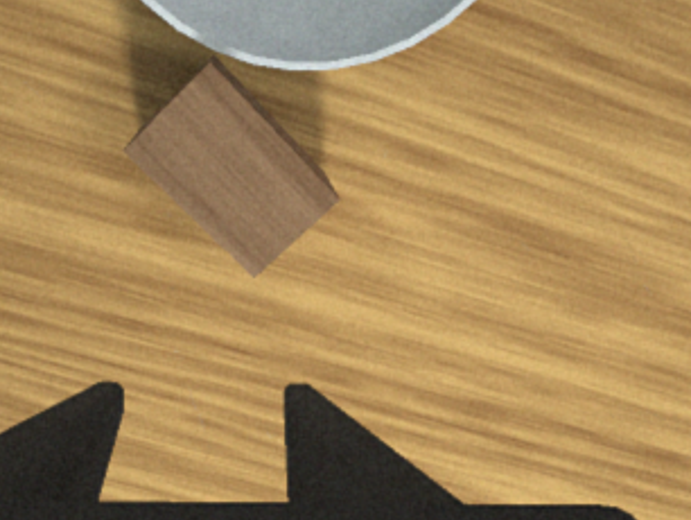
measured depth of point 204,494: 39.3 cm.
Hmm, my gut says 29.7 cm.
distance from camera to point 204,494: 39.3 cm.
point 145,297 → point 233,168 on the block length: 10.2 cm.
